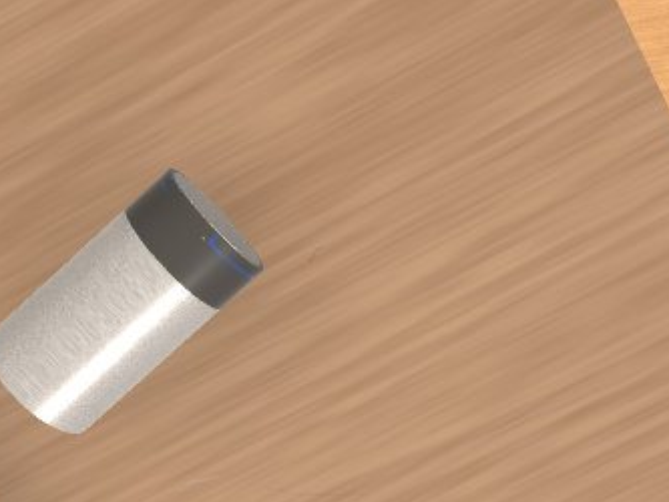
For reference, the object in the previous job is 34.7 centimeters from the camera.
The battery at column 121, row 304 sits 22 centimeters from the camera.
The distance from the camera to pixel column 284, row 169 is 25 centimeters.
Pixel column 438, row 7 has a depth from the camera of 24.6 centimeters.
